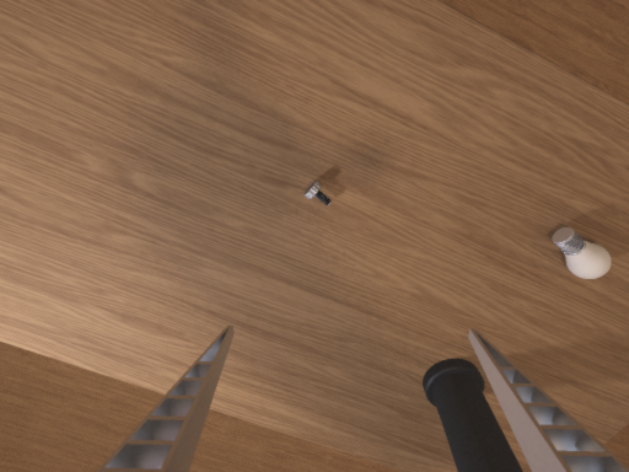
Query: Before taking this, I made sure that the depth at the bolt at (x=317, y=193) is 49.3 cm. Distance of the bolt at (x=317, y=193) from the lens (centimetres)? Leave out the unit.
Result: 49.3
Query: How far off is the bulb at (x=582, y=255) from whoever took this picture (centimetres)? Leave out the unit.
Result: 49.5
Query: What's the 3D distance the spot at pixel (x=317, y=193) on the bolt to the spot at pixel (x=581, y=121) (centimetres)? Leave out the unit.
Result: 35.4
